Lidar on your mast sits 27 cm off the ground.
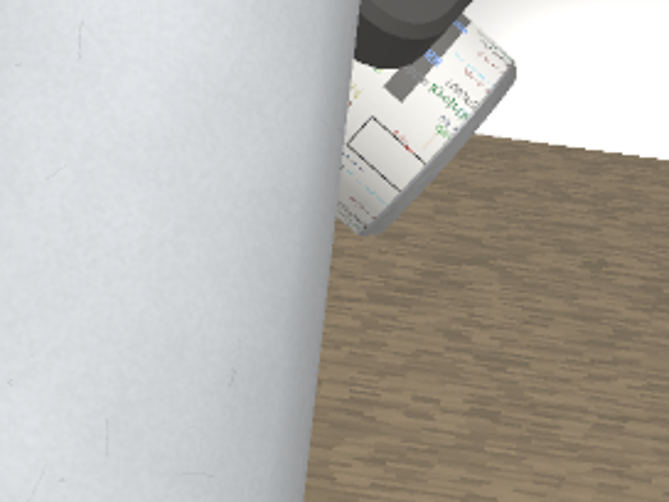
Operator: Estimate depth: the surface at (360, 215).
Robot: 78.7 cm
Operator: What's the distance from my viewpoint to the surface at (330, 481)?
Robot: 315.2 cm
